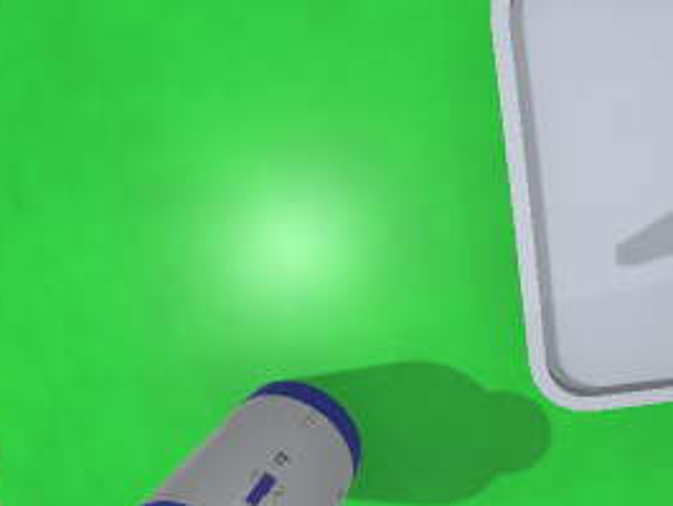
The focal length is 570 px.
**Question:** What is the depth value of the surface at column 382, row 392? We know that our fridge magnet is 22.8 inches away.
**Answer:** 9.1 inches

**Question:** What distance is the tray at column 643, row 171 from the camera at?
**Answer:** 7 inches

